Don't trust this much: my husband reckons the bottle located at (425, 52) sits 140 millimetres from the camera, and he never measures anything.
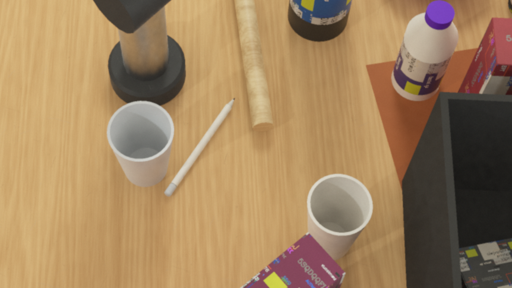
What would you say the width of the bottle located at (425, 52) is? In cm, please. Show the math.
Distance ~ 110.0 cm
Endpoints: (402, 42), (451, 58)
Apparent size = sqrt((451 - 402)**2 + (58 - 42)**2) = 52 px
Focal length ~ 980 px
Actual size = distance * apparent size / focal length = 110.0 * 52 / 980 = 5.8 cm
